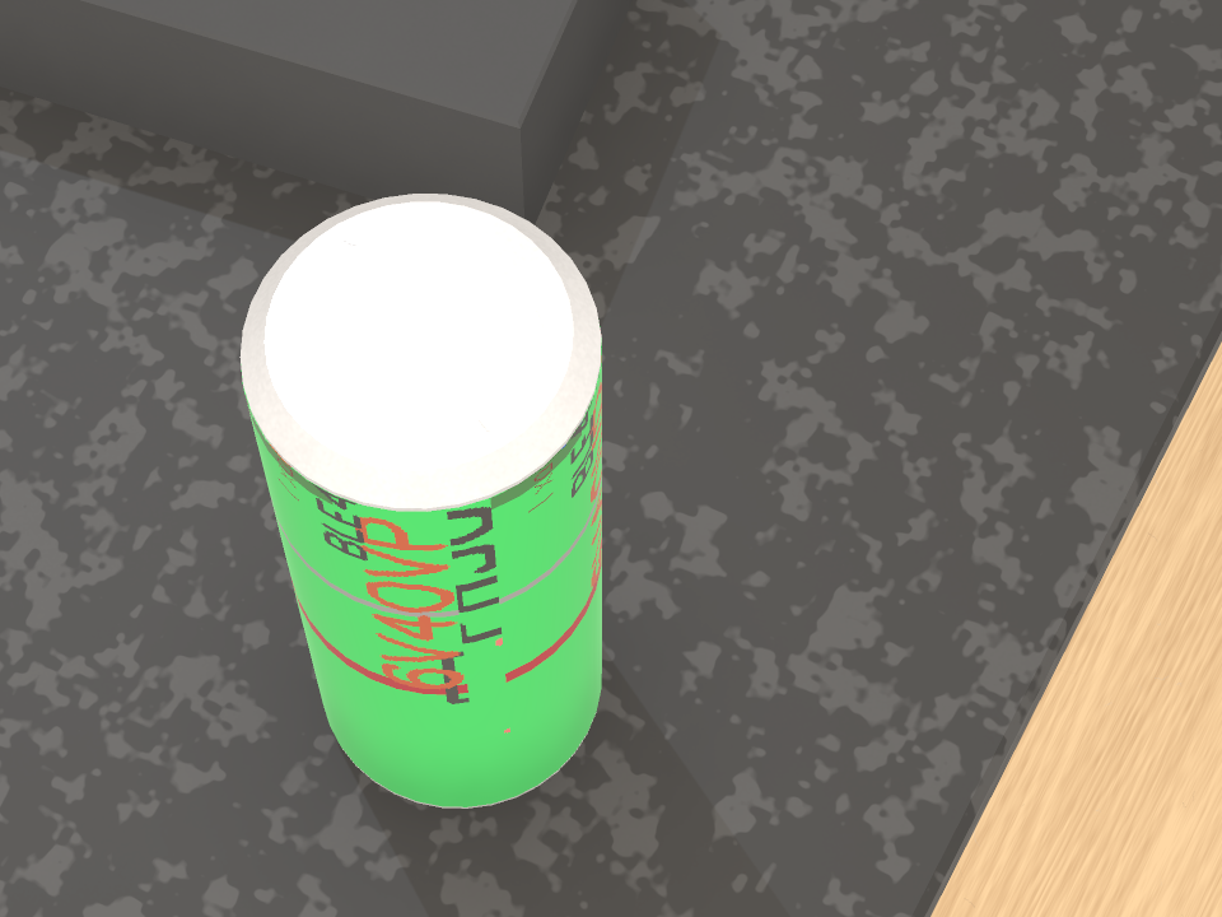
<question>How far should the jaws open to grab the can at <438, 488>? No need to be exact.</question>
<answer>0.05 metres.</answer>
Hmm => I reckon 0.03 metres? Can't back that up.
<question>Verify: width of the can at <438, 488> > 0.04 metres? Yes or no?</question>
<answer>Yes.</answer>
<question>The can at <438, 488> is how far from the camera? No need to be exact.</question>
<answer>0.37 metres.</answer>
